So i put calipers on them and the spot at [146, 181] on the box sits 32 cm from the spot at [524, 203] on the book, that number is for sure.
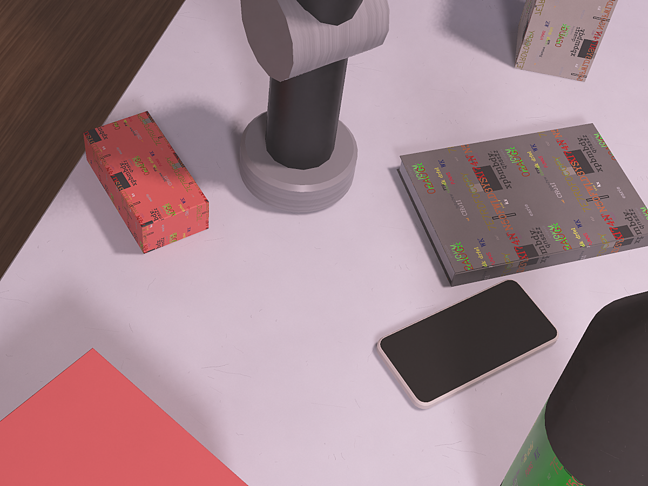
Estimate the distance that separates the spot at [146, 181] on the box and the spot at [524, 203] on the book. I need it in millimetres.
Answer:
320mm
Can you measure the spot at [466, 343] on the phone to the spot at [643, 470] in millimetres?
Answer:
267mm
